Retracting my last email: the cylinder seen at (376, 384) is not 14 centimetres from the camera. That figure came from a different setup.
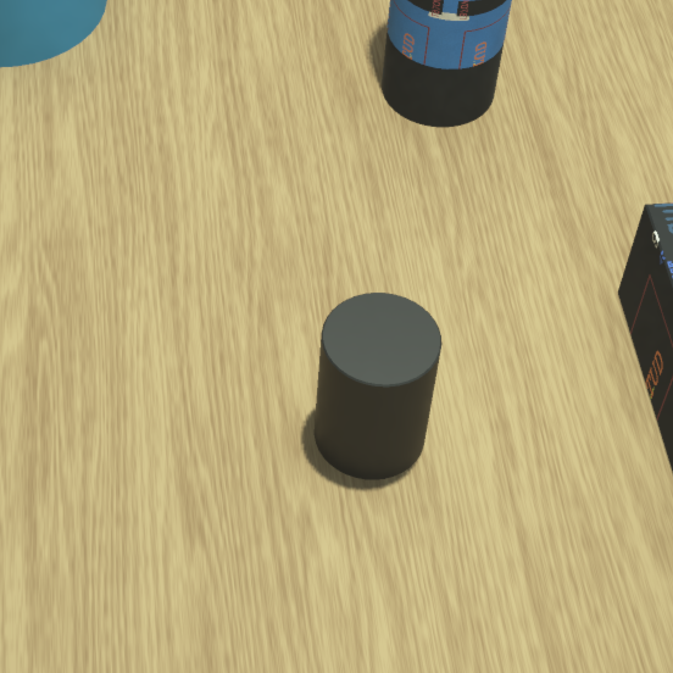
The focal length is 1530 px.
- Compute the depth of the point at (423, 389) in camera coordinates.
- 62.1 centimetres
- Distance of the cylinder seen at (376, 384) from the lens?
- 60.7 centimetres
